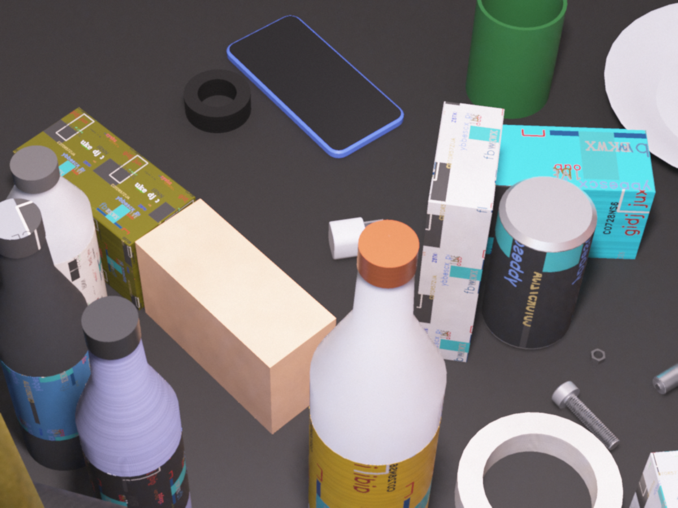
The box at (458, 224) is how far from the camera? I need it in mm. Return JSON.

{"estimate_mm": 886}

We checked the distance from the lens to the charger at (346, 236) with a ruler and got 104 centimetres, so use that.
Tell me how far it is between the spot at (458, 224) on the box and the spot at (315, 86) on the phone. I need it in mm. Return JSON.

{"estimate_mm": 316}

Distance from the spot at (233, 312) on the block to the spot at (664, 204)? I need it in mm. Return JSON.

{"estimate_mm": 380}

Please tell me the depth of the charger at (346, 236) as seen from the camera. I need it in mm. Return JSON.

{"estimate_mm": 1040}

